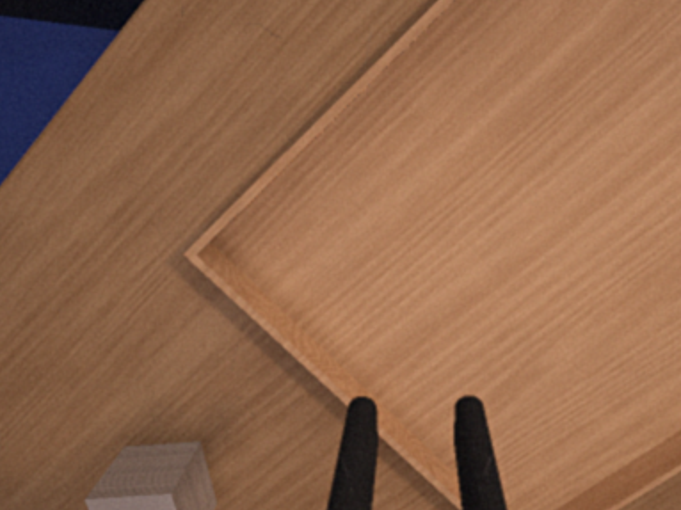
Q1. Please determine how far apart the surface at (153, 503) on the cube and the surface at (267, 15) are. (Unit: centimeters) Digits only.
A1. 22.7

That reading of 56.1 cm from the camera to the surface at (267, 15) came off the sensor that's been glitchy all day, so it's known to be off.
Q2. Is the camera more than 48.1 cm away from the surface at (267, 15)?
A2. no

